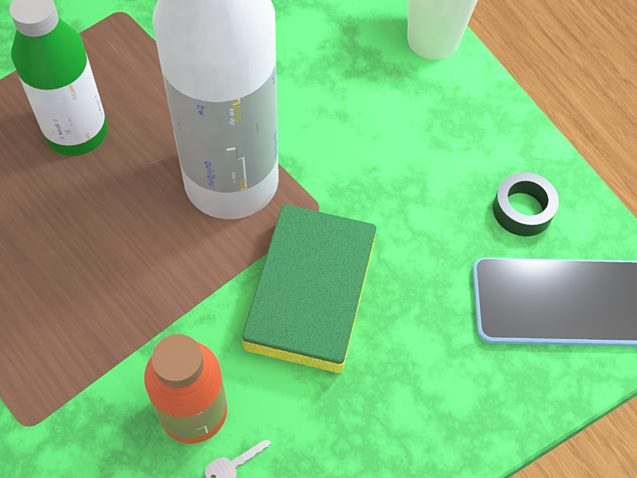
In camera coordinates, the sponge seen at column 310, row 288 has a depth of 645 mm.
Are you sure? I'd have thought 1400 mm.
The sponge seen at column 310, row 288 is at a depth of 645 mm.
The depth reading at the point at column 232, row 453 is 611 mm.
